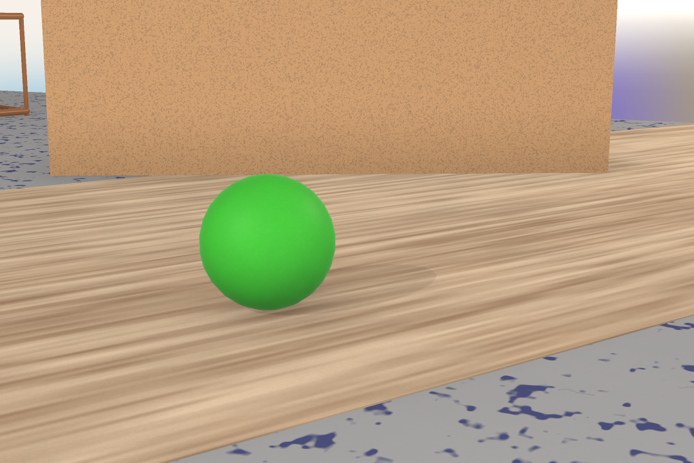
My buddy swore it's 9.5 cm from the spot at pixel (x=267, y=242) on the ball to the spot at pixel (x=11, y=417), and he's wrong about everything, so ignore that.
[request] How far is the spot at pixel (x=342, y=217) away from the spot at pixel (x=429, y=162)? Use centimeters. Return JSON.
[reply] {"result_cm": 12.7}
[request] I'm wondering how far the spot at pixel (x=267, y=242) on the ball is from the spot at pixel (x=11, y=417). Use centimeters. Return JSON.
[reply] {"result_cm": 8.4}
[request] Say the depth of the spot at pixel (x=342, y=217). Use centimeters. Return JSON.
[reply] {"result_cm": 42.6}
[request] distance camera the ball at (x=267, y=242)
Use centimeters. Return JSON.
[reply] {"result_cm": 27.2}
